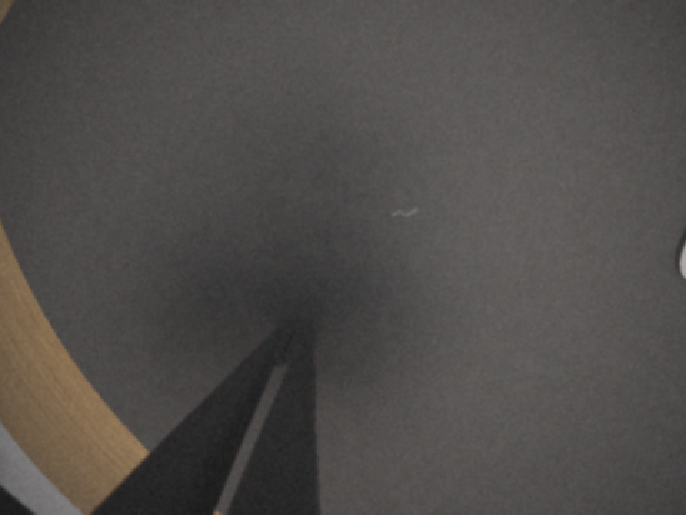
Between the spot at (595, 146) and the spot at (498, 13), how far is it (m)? 0.049m
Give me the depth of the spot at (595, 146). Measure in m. 0.076m
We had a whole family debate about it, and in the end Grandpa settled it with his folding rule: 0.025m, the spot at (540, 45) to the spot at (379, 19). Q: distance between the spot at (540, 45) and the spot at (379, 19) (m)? 0.025m
